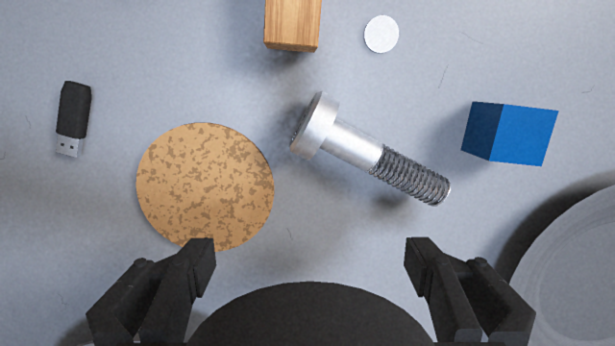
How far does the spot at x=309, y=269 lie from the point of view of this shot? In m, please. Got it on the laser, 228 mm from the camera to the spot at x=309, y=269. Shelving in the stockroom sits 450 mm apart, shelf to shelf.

0.228 meters

